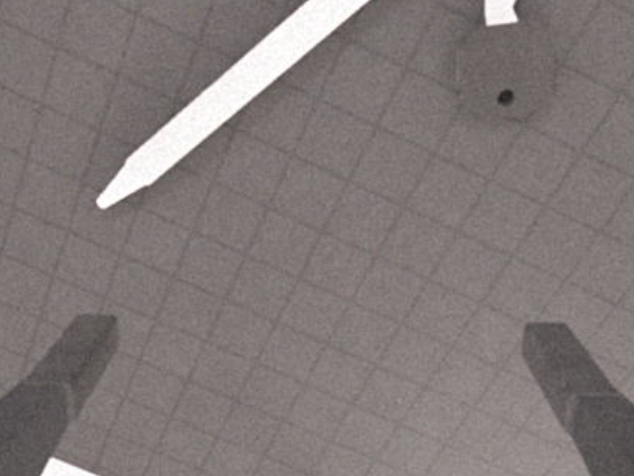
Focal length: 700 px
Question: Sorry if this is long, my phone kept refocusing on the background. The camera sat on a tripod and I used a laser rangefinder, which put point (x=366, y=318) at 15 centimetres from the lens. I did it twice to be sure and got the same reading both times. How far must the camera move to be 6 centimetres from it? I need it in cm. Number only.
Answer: 9

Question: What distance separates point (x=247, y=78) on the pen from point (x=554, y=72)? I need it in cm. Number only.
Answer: 5

